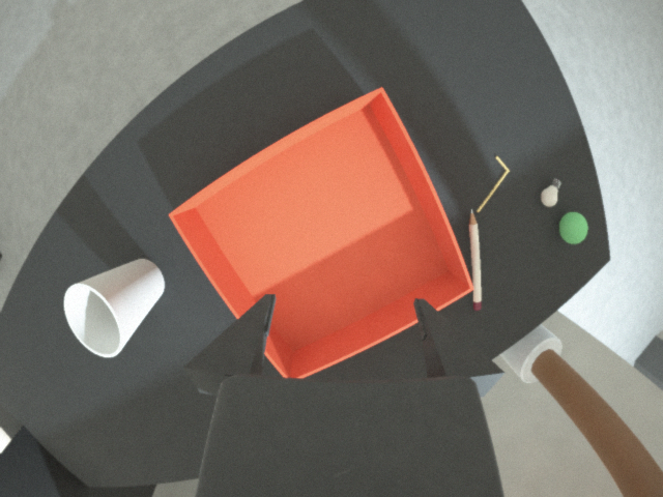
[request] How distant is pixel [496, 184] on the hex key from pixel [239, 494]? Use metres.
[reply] Approx. 0.352 meters
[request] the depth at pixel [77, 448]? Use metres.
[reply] Approx. 0.421 meters
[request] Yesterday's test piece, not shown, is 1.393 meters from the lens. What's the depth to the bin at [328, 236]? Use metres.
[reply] Approx. 0.302 meters
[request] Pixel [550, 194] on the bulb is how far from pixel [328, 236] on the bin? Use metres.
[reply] Approx. 0.277 meters
